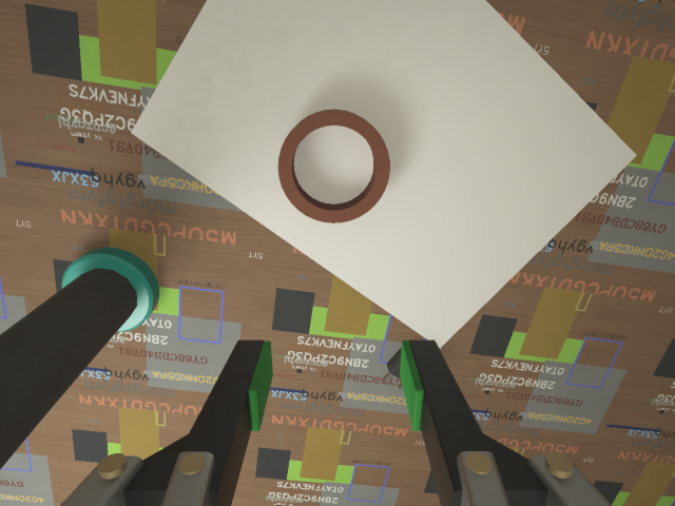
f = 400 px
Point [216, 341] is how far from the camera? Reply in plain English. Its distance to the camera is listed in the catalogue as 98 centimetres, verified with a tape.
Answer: That's 98 centimetres.
